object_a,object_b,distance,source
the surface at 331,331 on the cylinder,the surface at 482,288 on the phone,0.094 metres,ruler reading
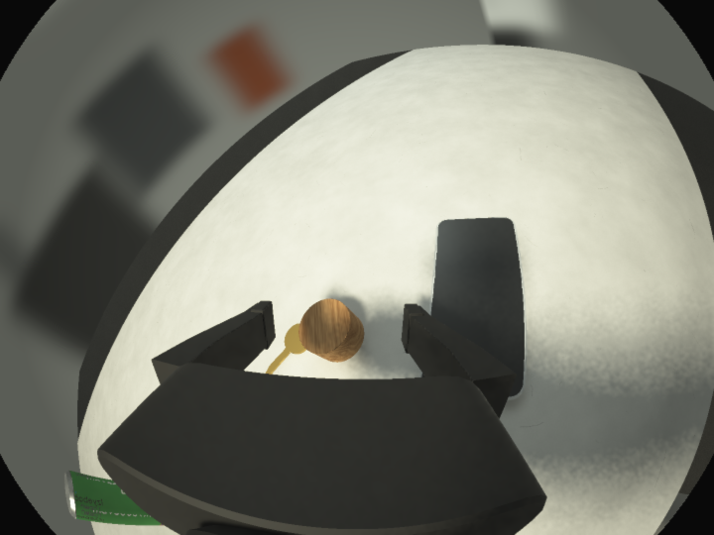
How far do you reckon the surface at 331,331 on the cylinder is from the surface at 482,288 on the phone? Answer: 0.094 metres
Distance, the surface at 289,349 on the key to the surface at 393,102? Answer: 0.402 metres
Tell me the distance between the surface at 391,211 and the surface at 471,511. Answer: 0.211 metres
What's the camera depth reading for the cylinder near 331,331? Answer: 0.145 metres
